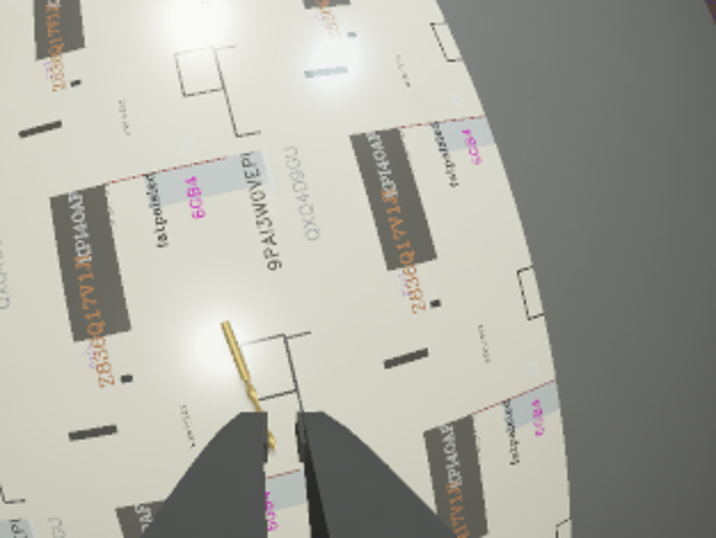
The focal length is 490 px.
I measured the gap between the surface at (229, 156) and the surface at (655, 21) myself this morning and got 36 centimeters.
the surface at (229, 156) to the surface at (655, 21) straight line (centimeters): 36
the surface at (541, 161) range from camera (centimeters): 25.5
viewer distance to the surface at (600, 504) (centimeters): 24.1
